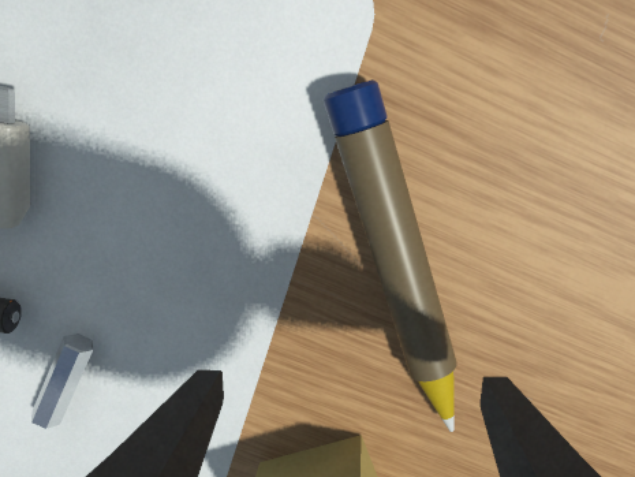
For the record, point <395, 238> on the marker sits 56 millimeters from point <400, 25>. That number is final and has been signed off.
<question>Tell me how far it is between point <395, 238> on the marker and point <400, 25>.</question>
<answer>It comes to 56 millimeters.</answer>
